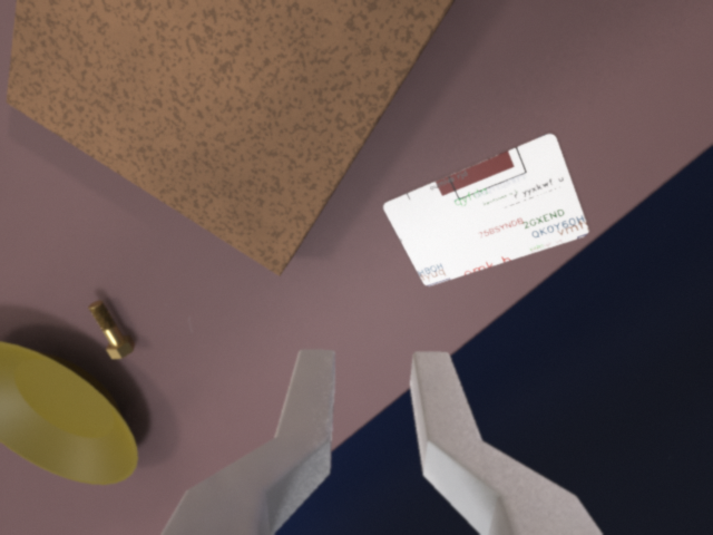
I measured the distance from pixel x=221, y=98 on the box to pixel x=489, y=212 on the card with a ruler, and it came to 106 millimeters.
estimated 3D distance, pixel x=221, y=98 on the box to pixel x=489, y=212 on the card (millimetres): 106
